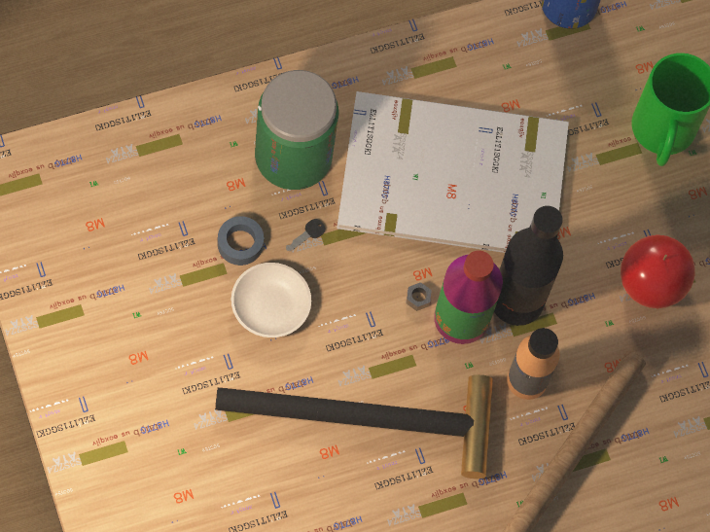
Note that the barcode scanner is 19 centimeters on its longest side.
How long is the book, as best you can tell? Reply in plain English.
The longest visible dimension of the book is 24 centimeters.
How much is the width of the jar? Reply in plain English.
In reality, the jar is 9 centimeters wide.
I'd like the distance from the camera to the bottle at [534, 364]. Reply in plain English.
The bottle at [534, 364] has a depth from the camera of 246 centimeters.
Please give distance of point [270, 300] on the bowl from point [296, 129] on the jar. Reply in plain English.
The segment joining point [270, 300] on the bowl and point [296, 129] on the jar has a length of 20 centimeters.
